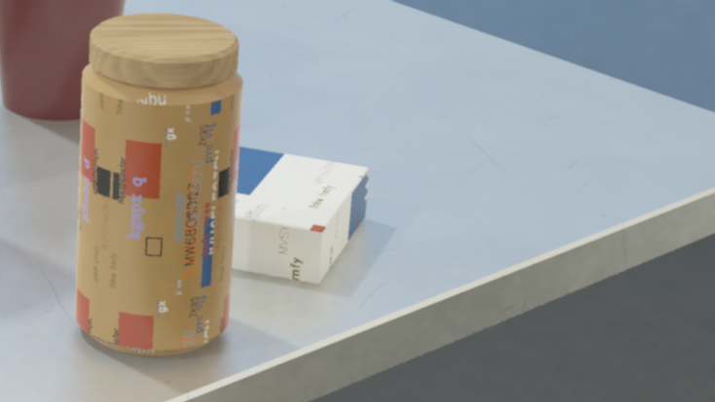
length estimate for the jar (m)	0.15
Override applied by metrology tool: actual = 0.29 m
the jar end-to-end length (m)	0.29
